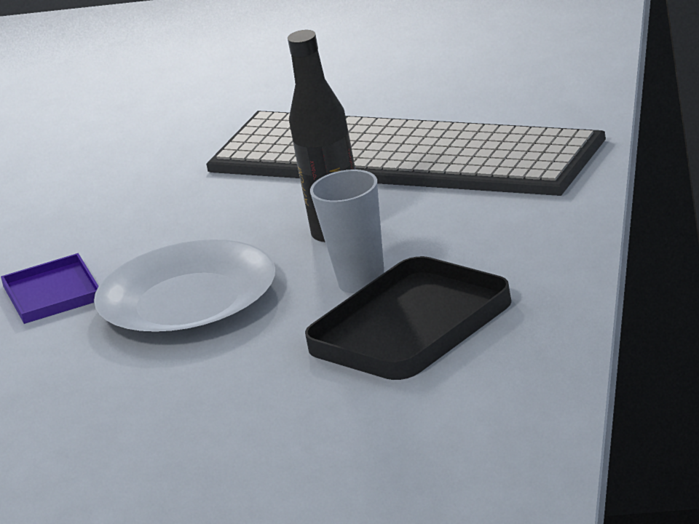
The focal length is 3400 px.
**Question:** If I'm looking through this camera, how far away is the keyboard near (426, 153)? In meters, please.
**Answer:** 3.75

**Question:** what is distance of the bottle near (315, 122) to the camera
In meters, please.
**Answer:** 3.57

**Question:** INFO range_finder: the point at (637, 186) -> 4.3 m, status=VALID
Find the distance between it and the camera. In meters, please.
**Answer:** 4.3

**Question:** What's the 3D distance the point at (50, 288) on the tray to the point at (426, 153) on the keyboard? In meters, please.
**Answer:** 0.44

